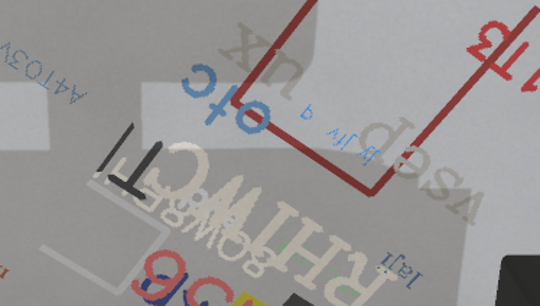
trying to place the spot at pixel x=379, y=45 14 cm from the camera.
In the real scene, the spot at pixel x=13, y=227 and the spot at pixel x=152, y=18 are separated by 4.9 cm, point to point.
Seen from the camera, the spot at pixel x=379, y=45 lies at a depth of 14.2 cm.
